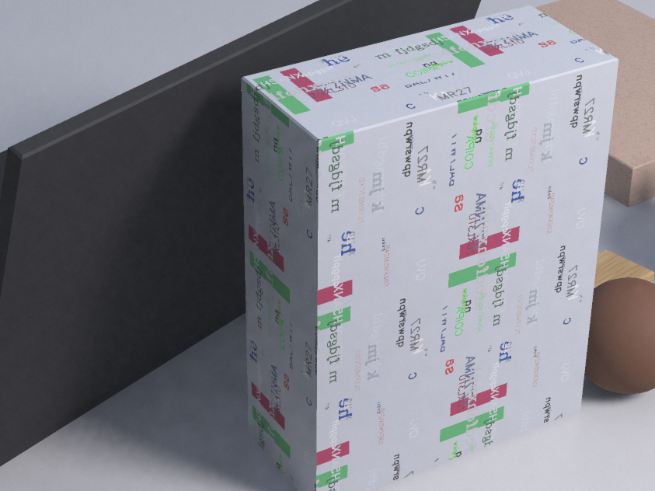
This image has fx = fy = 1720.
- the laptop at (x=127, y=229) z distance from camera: 29.4 inches.
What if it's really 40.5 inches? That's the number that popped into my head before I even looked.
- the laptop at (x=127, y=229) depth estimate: 29.4 inches.
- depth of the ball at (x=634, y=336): 31.9 inches.
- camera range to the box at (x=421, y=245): 28.5 inches.
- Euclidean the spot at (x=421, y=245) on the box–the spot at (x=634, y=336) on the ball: 5.6 inches.
